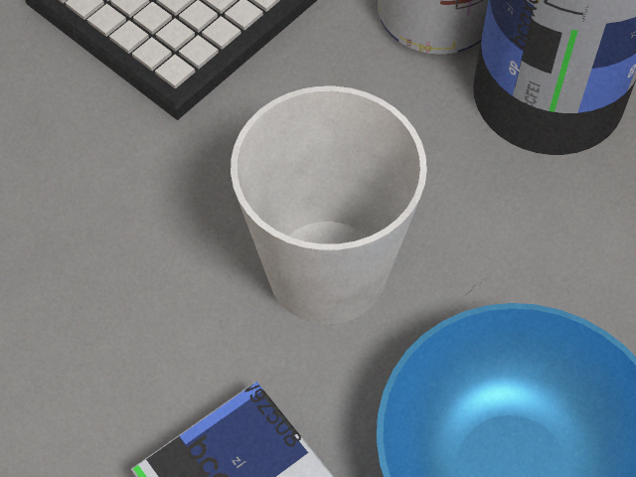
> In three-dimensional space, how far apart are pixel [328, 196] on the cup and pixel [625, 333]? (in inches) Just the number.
6.7
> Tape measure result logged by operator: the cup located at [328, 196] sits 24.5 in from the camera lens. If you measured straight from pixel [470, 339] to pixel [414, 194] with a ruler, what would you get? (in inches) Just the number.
3.5
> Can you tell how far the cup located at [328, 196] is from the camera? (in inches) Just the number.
24.5
